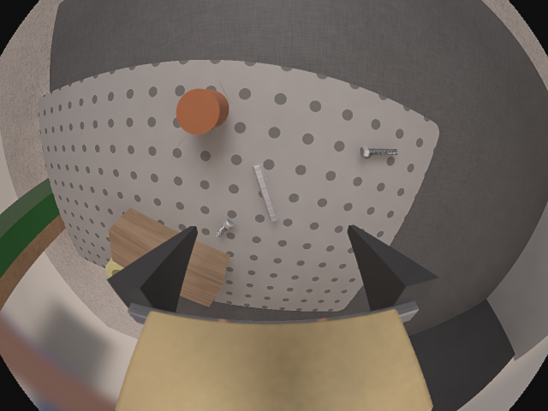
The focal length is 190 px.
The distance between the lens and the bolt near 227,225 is 18.8 centimetres.
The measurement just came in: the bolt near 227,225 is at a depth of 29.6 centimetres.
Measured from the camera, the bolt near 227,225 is 29.6 centimetres away.
